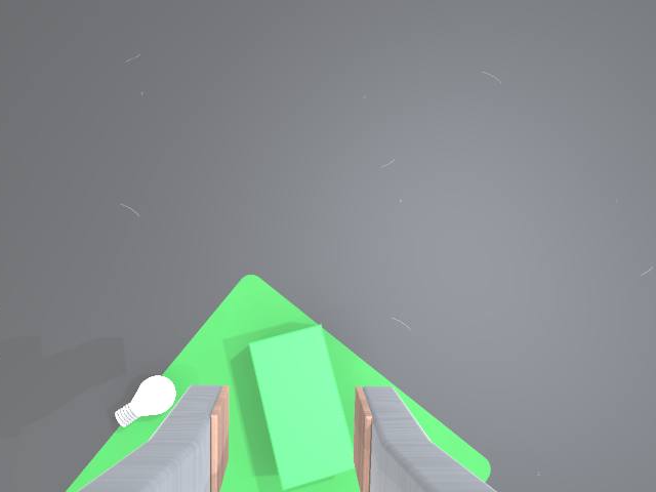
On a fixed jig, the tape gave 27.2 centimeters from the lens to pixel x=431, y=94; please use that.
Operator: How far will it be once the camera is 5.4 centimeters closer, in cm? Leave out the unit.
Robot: 21.8
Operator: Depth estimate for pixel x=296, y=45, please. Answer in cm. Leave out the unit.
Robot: 27
